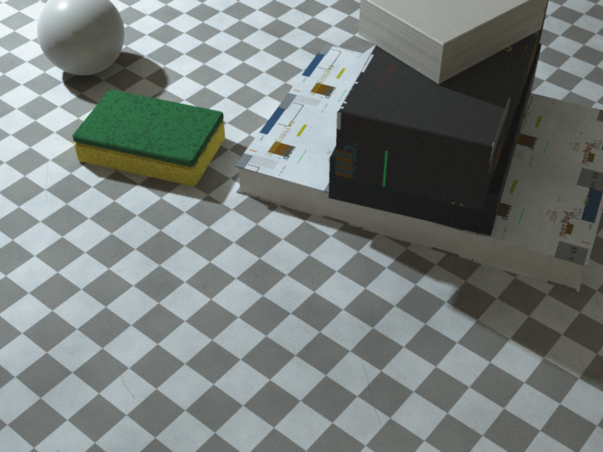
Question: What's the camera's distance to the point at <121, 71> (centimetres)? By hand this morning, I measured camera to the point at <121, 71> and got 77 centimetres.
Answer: 77 centimetres

